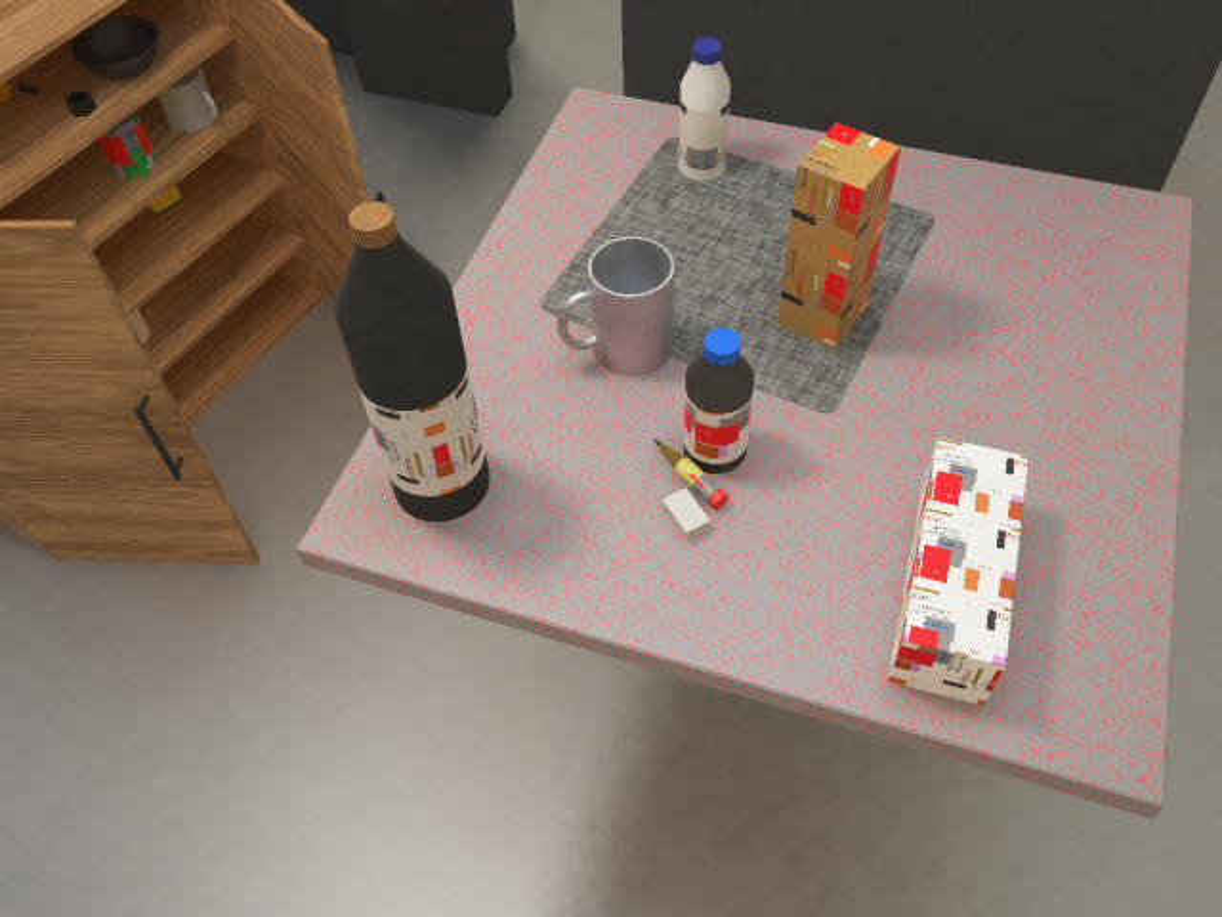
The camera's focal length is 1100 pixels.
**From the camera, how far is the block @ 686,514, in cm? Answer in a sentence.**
It's about 95.1 cm away.

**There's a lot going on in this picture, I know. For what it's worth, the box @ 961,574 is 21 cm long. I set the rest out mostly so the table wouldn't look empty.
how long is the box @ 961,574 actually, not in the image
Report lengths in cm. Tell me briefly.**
Using the given value, 21 cm.

